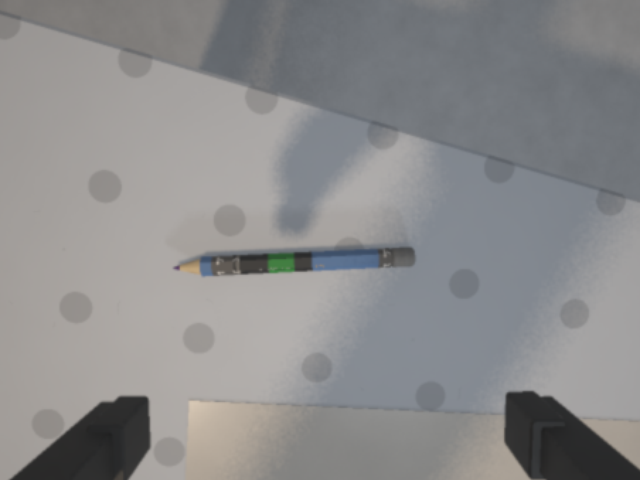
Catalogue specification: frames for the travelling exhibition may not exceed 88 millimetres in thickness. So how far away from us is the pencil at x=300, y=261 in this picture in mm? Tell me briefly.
Measured from the camera, the pencil at x=300, y=261 is 230 millimetres away.
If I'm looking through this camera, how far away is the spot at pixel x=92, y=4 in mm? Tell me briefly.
The spot at pixel x=92, y=4 sits 1023 millimetres from the camera.
